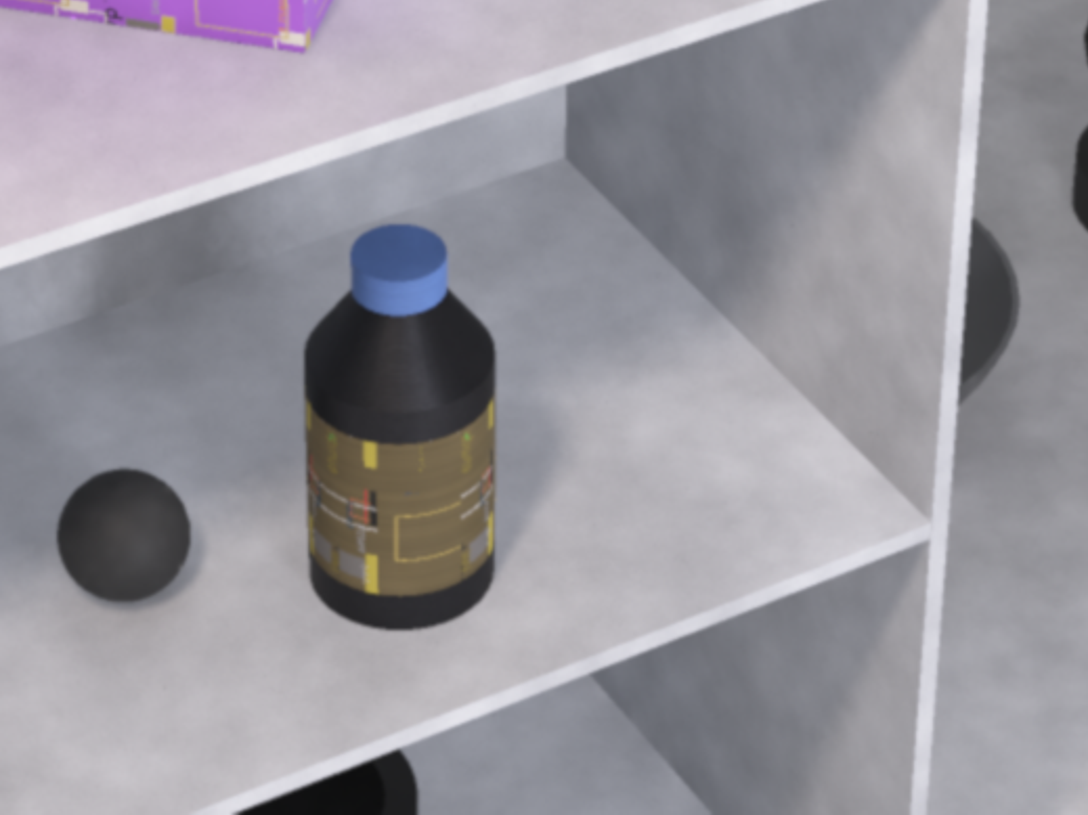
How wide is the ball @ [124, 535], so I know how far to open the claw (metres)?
Edge to edge, the ball @ [124, 535] spans 0.04 m.
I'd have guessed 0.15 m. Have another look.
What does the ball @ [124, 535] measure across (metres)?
The width of the ball @ [124, 535] is 0.04 m.
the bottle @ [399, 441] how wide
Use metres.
The span of the bottle @ [399, 441] from edge to edge is 0.06 m.
